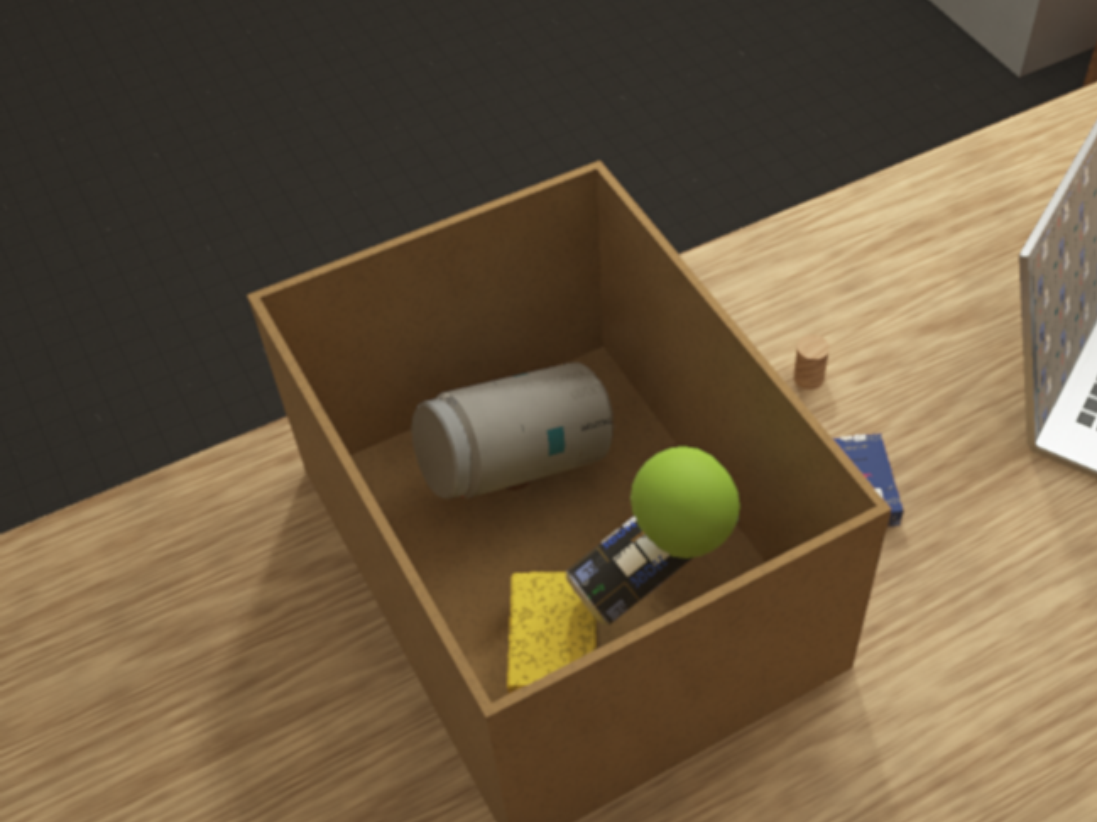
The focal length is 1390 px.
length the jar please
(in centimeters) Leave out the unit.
16.1

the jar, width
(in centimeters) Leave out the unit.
8.4

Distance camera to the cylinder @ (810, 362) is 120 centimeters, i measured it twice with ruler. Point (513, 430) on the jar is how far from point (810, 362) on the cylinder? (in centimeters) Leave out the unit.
28.5

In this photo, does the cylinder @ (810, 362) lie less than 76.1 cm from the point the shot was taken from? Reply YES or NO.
NO

